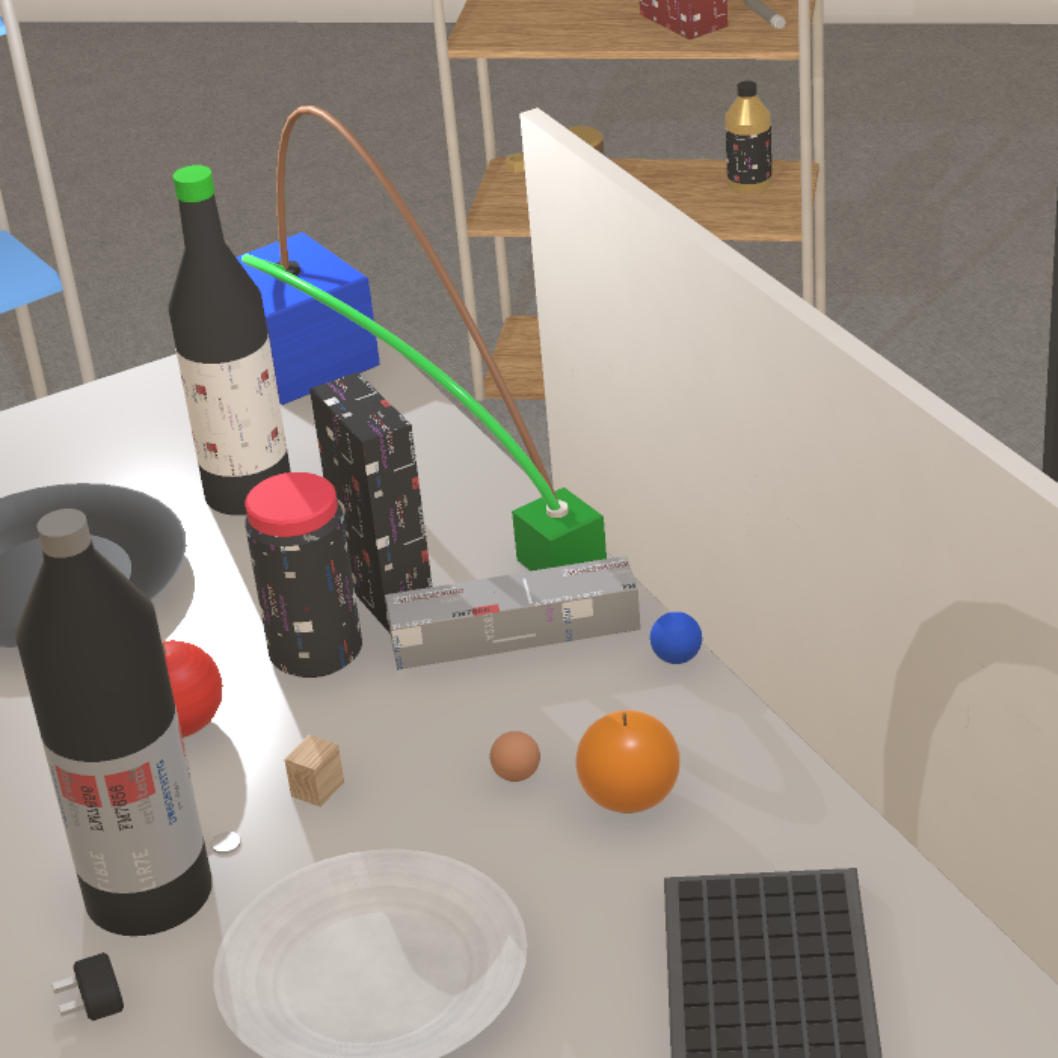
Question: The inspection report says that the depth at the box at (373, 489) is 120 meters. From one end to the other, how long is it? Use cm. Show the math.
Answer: 120 meters can't be right, so I'll go by the picture.
Depth: about 183.4 cm
Edges: (355, 373), (390, 593)
Apparent span = sqrt((390 - 355)^2 + (593 - 373)^2) = 223 px
Focal length: about 2380 px
Real span = depth * apparent span / focal length = 183.4 * 223 / 2380 = 17.2 cm
